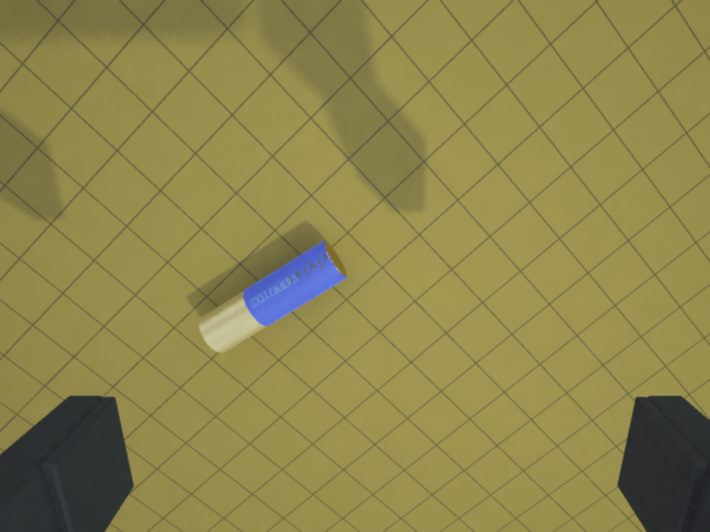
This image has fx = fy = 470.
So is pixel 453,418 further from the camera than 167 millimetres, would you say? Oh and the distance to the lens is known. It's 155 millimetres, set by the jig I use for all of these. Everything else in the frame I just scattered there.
Nope
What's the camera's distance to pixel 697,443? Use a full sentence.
Seen from the camera, pixel 697,443 lies at a depth of 66 millimetres.
